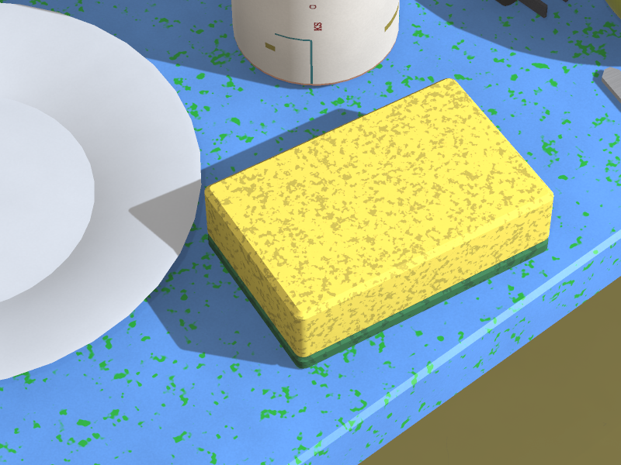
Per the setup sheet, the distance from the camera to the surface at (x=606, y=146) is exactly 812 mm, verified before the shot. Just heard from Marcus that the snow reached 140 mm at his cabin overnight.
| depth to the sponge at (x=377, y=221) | 749 mm |
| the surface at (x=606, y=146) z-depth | 812 mm |
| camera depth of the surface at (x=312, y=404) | 739 mm |
